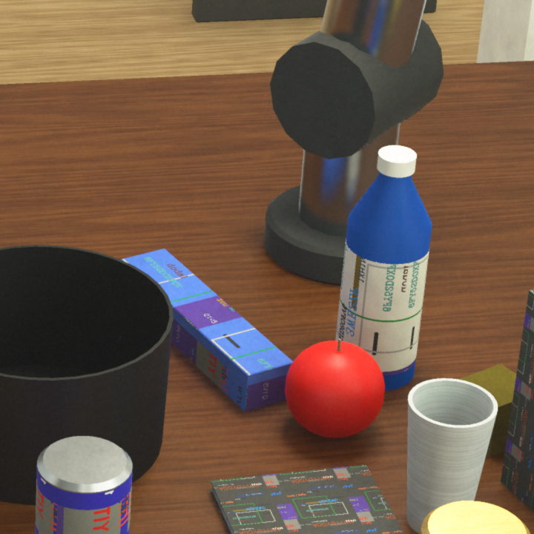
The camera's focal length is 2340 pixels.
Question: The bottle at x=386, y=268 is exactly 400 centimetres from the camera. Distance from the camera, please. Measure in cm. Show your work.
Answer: Distance from the camera ≈ 400.0 cm (given)
There's nothing to calculate: the depth is 400.0 cm.
